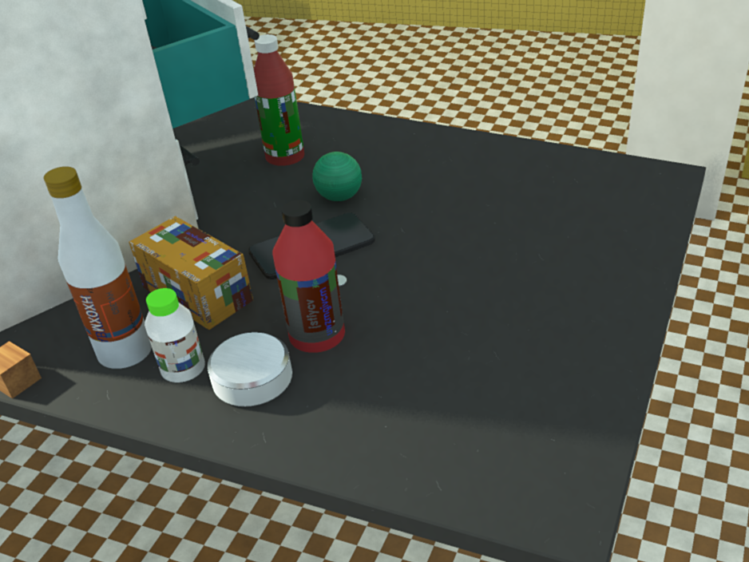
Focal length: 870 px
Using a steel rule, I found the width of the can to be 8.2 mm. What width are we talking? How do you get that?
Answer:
8.2 mm can't be right, so I'll go by the picture.
Depth ≈ 90.8 cm
Endpoints: (211, 379), (289, 359)
Apparent size = √((289 − 211)² + (379 − 359)²) = 81 px
True size = depth × apparent size ÷ focal length = 90.8 × 81 ÷ 870 = 8.5 cm
